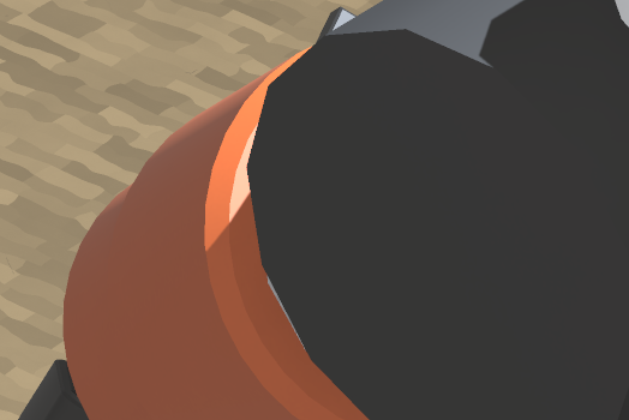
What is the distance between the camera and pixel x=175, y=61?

The camera sees pixel x=175, y=61 at a depth of 3.244 metres.

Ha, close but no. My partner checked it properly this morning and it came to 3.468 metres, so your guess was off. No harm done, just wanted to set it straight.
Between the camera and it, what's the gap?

Pixel x=175, y=61 is at a depth of 3.468 metres.

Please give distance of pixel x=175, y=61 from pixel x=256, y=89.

Measured point to point, pixel x=175, y=61 and pixel x=256, y=89 are 2.56 metres apart.

